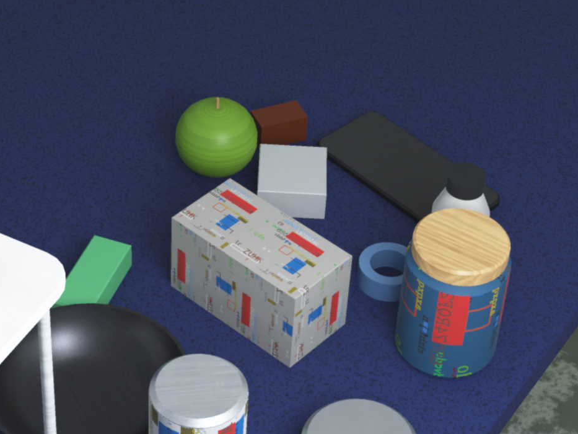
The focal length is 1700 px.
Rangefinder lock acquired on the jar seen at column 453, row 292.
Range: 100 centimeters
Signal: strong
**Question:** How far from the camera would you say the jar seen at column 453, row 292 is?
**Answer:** That's given as 100 centimeters.

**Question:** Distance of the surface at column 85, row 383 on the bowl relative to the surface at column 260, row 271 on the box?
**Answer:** It comes to 12.6 centimeters.

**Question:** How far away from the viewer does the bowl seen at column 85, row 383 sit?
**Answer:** The depth is 103 centimeters.

